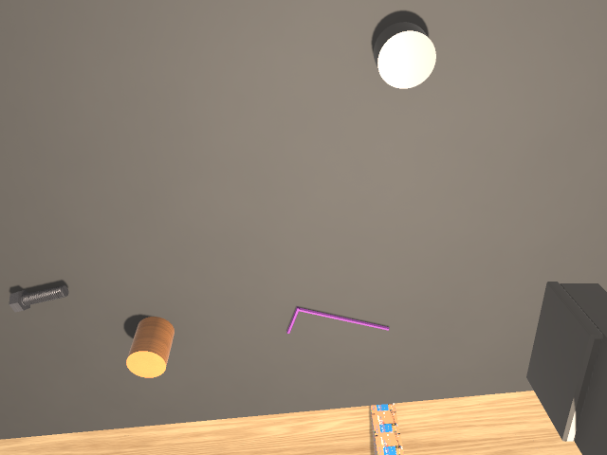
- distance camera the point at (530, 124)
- 37.6 centimeters.
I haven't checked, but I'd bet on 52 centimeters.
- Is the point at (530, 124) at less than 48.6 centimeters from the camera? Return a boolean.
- True
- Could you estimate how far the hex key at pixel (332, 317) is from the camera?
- 47 centimeters.
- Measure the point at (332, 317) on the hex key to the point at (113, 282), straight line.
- 18.6 centimeters.
